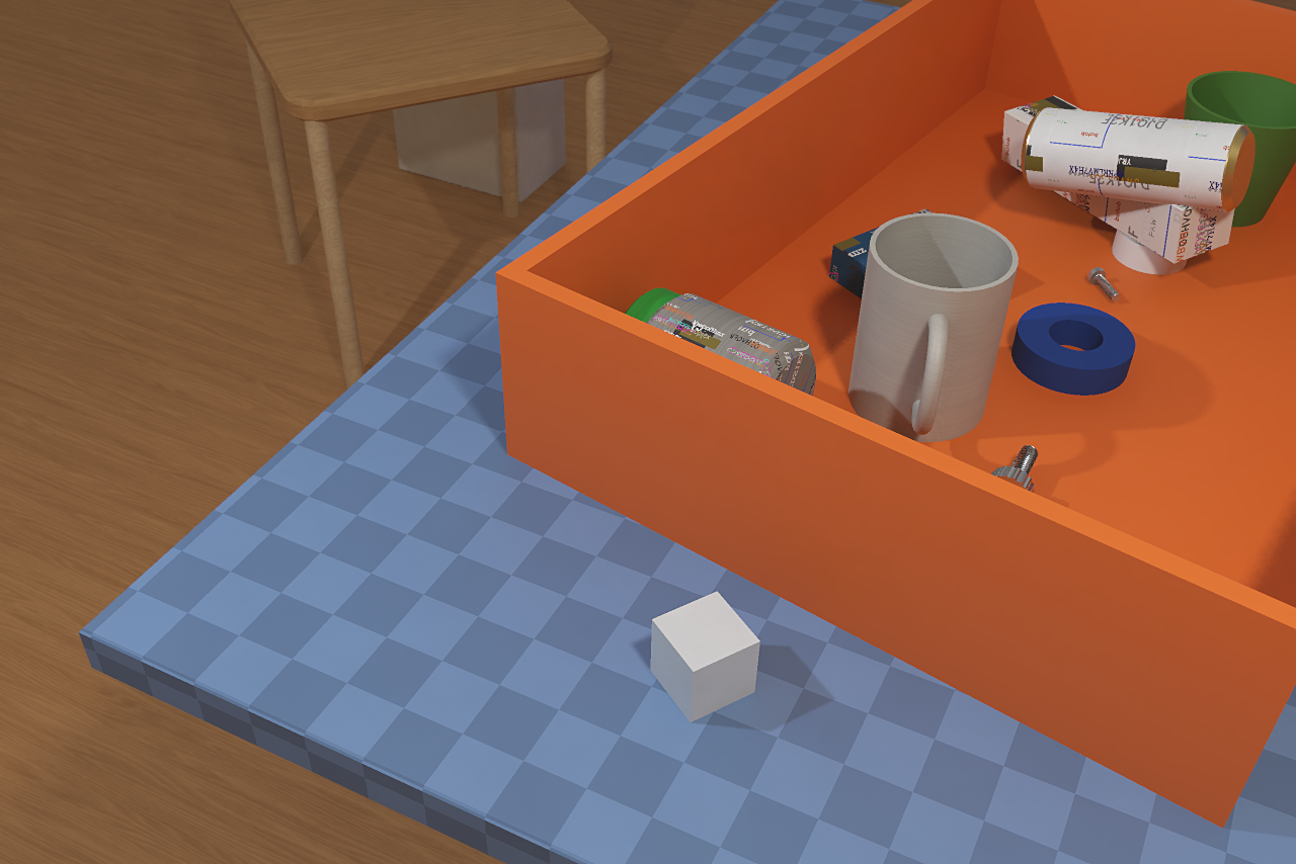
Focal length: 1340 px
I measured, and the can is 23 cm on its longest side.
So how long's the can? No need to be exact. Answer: 23 cm.
